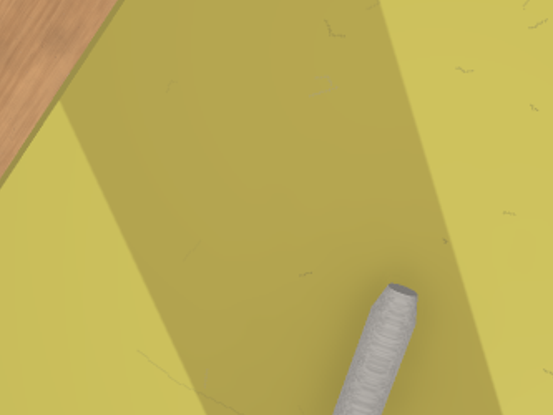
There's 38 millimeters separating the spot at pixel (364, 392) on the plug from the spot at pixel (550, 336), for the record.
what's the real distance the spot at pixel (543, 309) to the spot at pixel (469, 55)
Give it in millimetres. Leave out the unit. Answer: 50
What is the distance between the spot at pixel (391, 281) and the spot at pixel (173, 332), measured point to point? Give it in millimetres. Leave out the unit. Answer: 44
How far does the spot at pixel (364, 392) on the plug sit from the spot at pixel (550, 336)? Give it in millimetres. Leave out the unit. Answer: 38
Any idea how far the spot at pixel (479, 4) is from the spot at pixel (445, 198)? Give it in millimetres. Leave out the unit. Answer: 35
